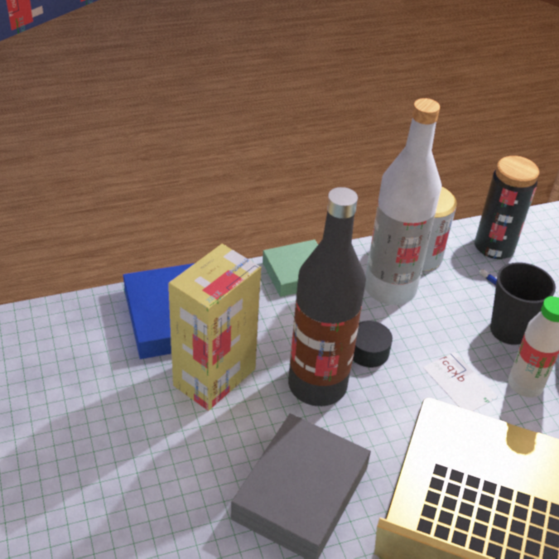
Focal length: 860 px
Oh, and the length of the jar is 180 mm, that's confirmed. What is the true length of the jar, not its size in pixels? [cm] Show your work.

Actual span = 18.0 cm (as stated)
Answer: 18.0 cm
